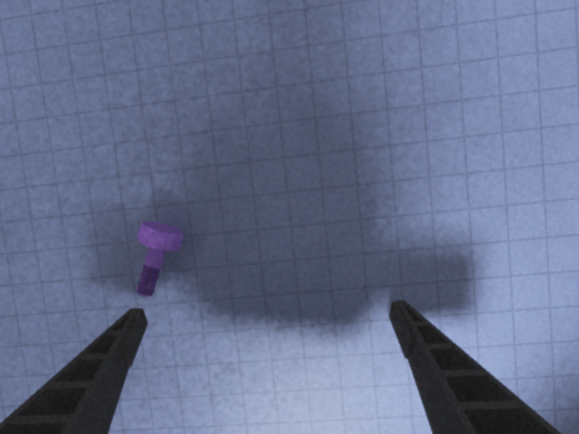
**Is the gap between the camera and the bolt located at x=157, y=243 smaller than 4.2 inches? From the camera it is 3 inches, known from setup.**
yes

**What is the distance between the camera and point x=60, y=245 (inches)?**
3.4 inches

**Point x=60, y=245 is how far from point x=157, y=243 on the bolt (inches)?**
1.3 inches

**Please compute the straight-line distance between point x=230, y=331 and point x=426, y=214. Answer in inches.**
2.3 inches

